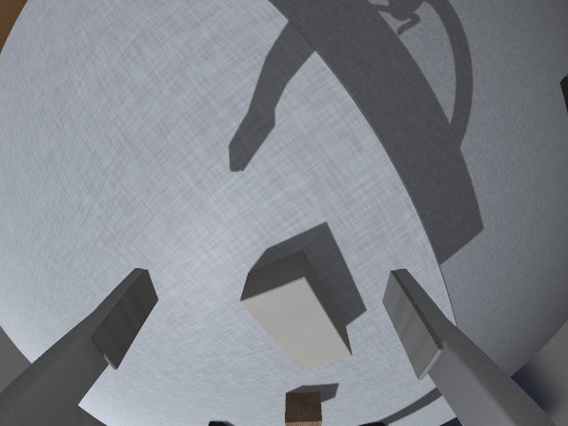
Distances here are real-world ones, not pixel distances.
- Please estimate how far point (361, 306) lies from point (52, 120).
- 0.311 m
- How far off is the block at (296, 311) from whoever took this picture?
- 0.128 m
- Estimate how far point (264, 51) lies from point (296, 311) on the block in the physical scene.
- 0.152 m
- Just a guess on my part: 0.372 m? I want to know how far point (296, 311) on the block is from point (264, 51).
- 0.152 m
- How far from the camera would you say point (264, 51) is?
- 0.109 m
